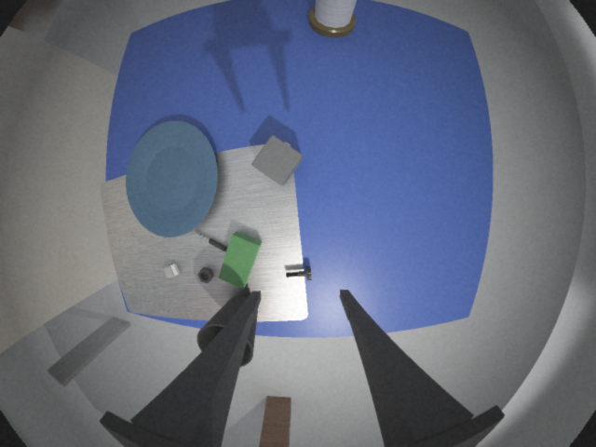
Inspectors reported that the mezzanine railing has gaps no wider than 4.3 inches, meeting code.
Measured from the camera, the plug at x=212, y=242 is 14.1 inches away.
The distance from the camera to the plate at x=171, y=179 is 13.6 inches.
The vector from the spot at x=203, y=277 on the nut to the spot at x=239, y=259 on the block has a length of 3.8 inches.
